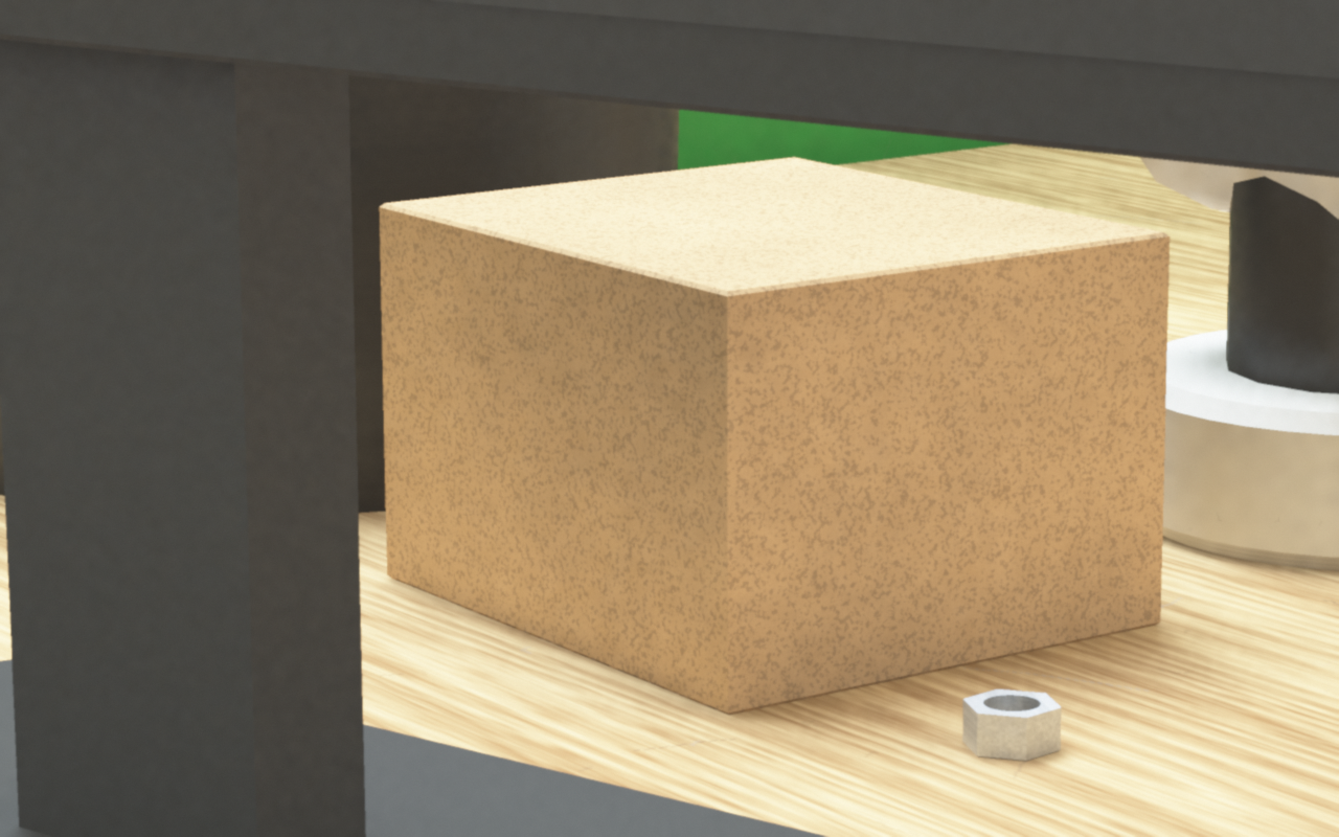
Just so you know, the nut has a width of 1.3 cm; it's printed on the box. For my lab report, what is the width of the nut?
1.3 cm
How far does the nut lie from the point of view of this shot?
roughly 51.1 cm
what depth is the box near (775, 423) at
roughly 52.8 cm
